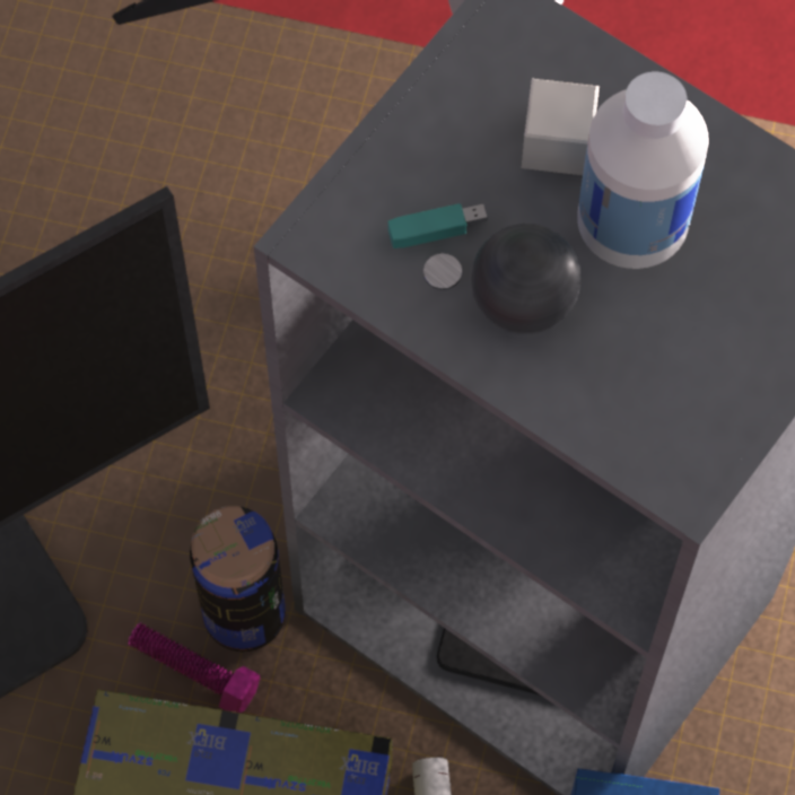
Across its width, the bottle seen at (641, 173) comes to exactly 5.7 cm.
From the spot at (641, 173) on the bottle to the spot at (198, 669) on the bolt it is 70.1 cm.
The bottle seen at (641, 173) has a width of 5.7 cm.
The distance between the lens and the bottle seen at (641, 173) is 118.9 cm.
